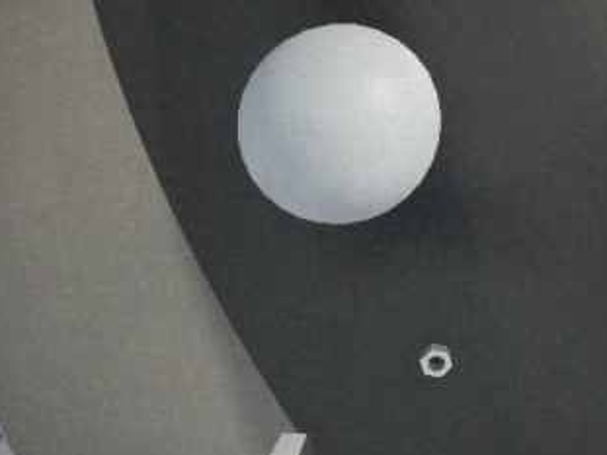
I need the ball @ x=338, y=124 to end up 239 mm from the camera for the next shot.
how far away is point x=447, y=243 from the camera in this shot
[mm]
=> About 189 mm.
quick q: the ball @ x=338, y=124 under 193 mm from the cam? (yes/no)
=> Yes.
